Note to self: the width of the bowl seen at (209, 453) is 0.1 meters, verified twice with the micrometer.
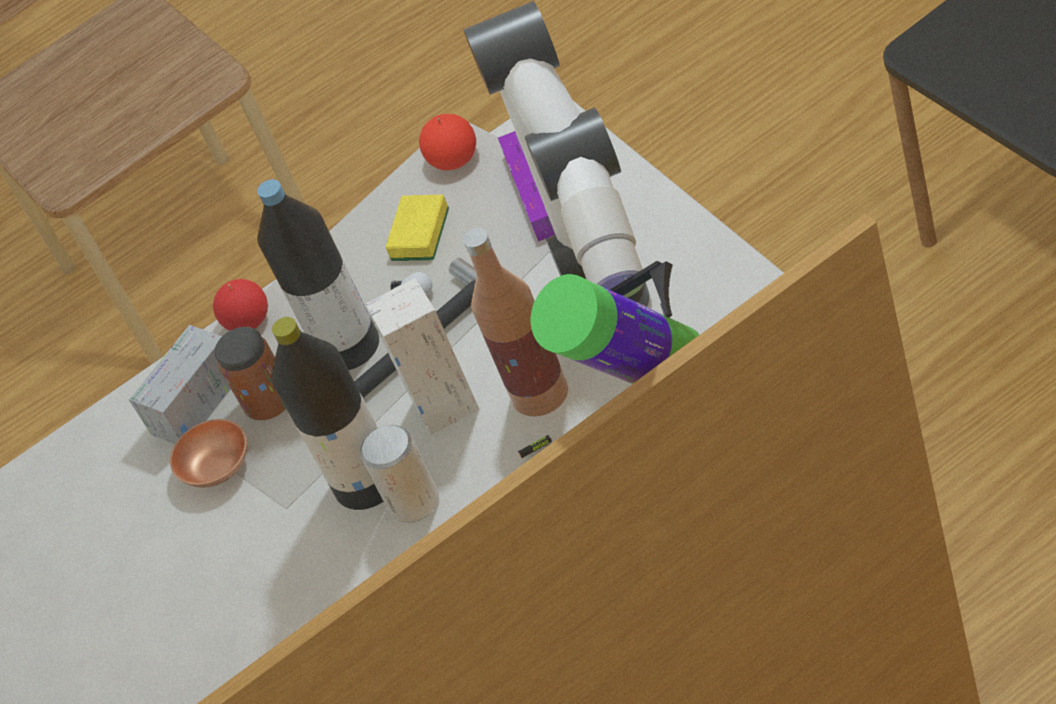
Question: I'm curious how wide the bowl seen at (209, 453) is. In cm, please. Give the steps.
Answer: Physical span = 10.0 cm (from the question)
No estimate is needed, so the answer is 10.0 cm.
